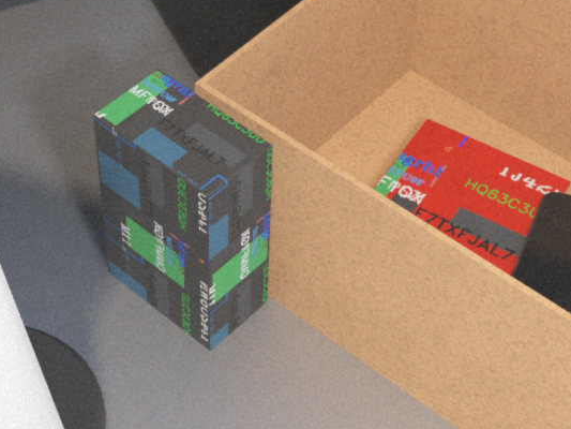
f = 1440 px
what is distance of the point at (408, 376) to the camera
About 98.3 centimeters
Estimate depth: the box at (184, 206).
About 91.7 centimeters
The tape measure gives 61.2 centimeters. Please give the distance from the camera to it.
61.2 centimeters
